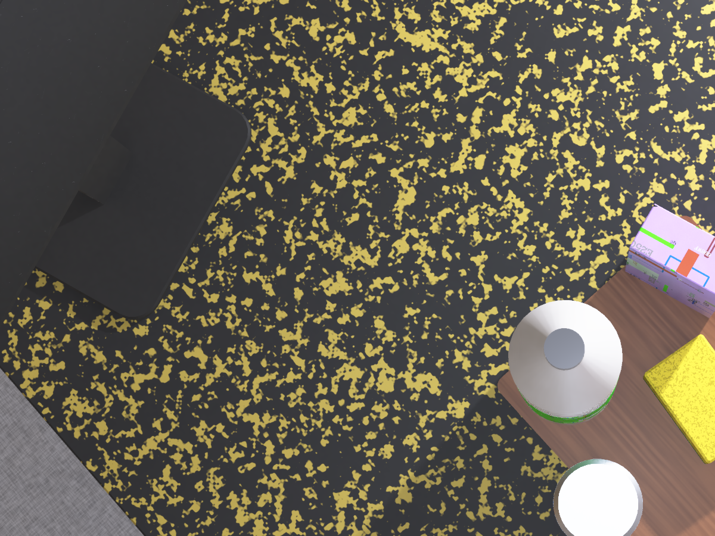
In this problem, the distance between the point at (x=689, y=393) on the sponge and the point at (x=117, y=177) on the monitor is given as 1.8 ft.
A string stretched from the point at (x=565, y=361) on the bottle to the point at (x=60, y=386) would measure 1.8 ft.
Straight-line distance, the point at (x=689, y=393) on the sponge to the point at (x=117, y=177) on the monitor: 1.8 ft.
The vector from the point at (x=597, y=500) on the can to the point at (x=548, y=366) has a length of 0.7 ft.
